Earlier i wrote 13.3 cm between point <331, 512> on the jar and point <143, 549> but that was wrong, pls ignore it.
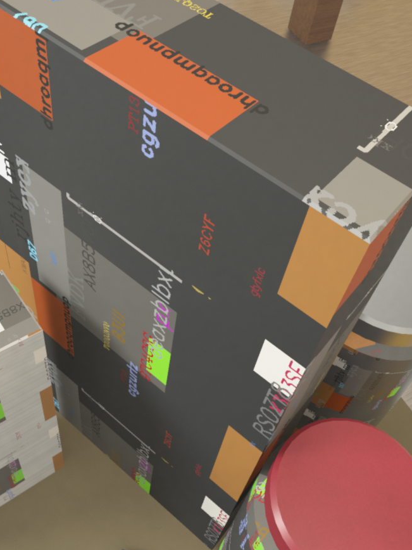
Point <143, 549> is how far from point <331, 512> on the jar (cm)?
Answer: 15.9
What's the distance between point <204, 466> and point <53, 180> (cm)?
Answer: 14.7
